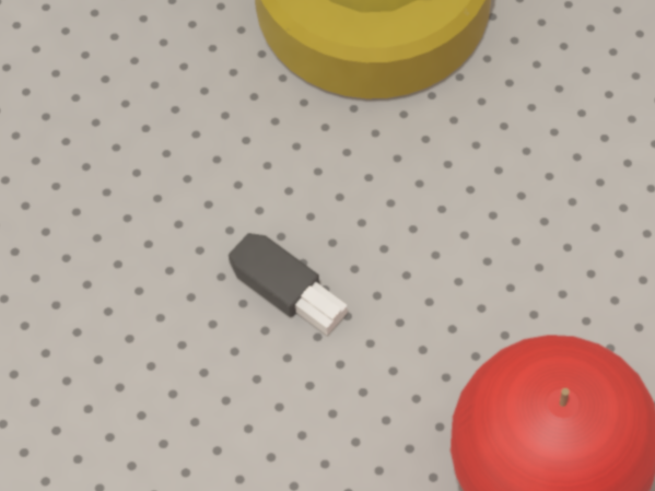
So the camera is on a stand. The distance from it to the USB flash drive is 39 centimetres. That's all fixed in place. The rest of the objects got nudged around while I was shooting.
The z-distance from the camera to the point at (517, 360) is 75.2 centimetres.
